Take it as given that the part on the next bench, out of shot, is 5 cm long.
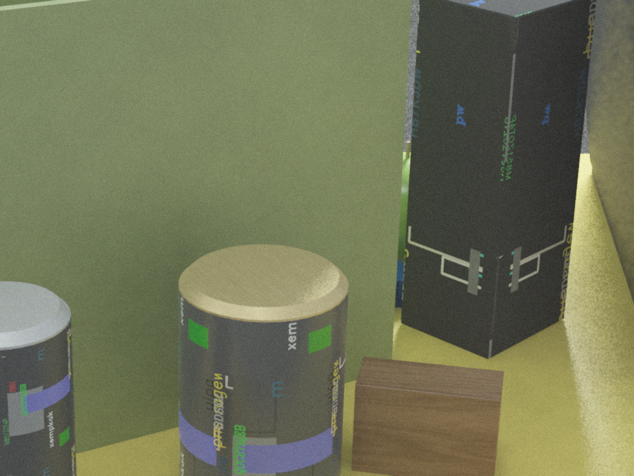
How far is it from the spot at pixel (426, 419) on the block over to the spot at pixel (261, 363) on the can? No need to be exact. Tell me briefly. Approximately 11 cm.
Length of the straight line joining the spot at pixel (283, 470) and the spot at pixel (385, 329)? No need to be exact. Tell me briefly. Looks like 16 cm.
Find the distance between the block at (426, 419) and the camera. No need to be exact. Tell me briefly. Close to 73 cm.
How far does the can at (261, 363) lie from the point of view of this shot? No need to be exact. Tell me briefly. The depth is 66 cm.
